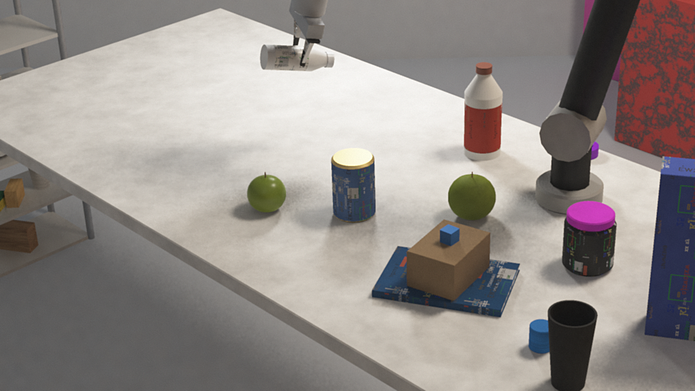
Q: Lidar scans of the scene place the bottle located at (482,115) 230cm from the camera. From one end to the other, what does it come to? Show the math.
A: Distance ≈ 230.0 cm (as stated)
Edge pixels: (482, 160), (484, 62)
Size in the image = √((484 − 482)² + (160 − 62)²) = 98 px
Focal length ≈ 1250 px
Physical size = distance × size in the image / focal length = 230.0 × 98 / 1250 = 18.0 cm
